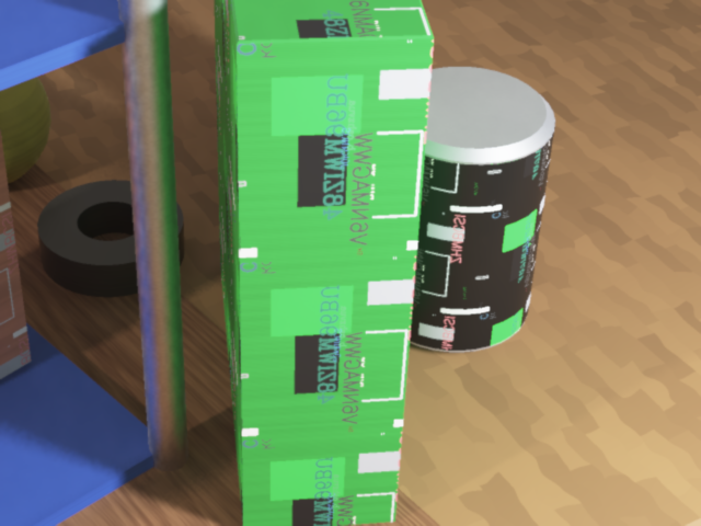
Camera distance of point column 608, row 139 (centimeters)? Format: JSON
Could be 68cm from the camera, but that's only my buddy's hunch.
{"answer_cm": 80.1}

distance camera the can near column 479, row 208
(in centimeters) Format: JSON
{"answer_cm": 60.1}

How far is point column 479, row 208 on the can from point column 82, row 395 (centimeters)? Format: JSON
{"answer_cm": 18.5}

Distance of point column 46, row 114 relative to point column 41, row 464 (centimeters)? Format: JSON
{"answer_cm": 21.1}

